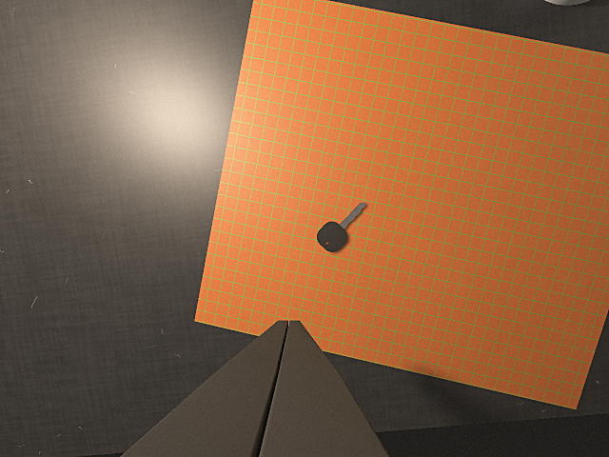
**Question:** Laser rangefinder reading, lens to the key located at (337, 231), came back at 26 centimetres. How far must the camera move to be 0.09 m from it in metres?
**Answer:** 0.17 m

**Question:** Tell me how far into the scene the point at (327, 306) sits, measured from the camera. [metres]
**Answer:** 0.269 m

